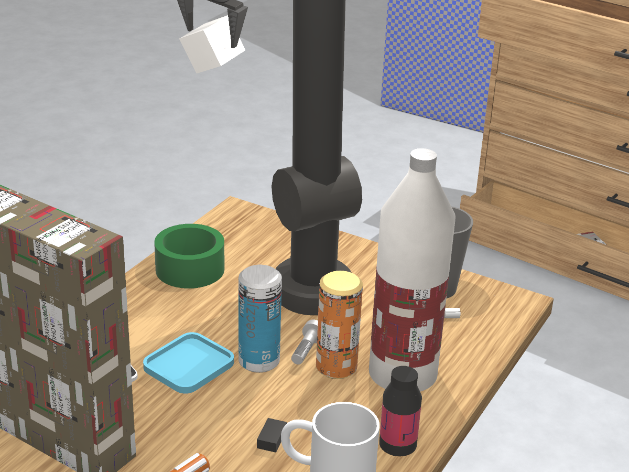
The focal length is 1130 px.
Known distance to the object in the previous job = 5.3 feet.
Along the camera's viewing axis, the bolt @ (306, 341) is 4.8 feet out.
